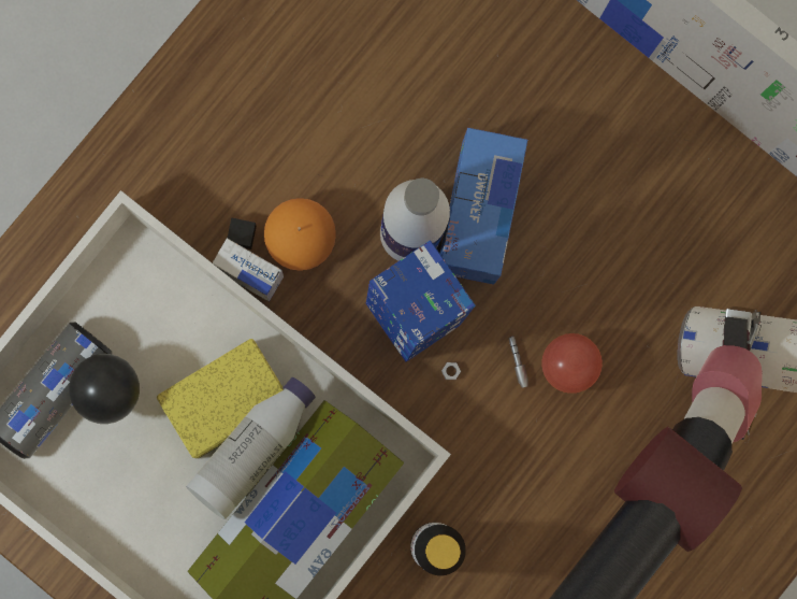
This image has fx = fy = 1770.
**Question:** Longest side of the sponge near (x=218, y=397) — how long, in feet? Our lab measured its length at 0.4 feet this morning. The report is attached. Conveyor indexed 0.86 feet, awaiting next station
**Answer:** 0.4

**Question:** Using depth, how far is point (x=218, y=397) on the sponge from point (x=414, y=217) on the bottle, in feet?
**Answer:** 1.1

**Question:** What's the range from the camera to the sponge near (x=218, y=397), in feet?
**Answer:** 6.4

